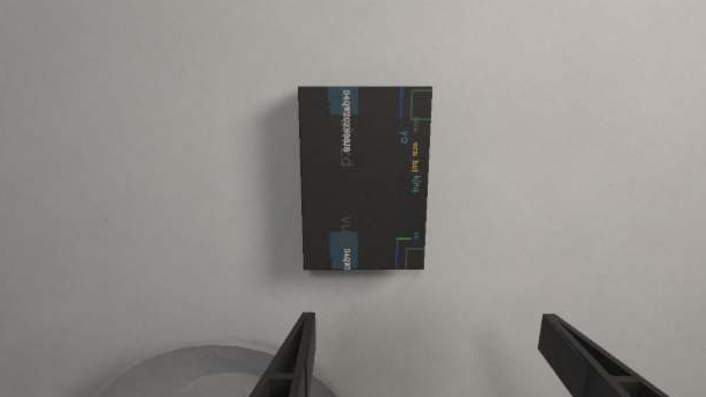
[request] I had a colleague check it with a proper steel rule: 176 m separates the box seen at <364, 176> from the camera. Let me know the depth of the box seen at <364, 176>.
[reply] About 176 millimeters, going by the photo. Is 176 m a typo?
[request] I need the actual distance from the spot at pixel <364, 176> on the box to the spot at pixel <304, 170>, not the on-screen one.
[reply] Around 27 millimeters.
